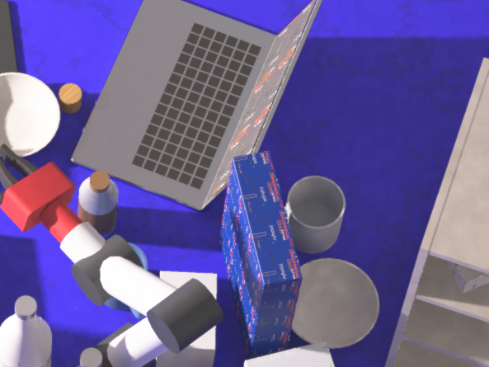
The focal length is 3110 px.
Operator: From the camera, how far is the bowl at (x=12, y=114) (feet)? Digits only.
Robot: 15.6
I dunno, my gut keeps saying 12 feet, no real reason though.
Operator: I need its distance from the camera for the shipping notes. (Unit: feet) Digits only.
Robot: 15.6
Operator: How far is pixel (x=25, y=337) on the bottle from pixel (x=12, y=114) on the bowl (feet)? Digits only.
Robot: 1.7
